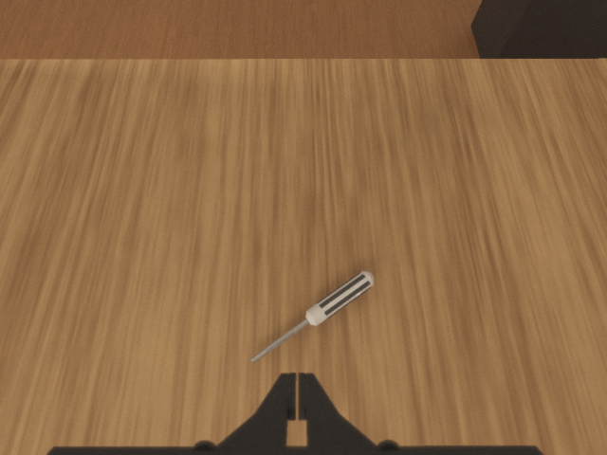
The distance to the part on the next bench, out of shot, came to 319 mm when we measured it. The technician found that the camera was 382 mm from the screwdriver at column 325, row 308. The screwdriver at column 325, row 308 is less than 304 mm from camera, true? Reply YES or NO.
NO.
